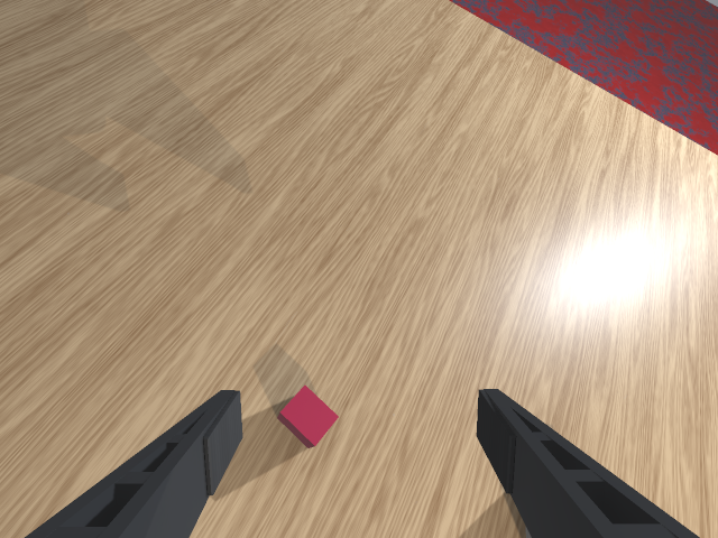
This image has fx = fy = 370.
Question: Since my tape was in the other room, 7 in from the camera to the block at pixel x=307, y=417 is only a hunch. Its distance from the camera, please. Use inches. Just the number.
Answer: 8.8

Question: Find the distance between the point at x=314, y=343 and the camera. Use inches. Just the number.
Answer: 11

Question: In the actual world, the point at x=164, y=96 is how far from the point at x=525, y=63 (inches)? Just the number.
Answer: 19.1

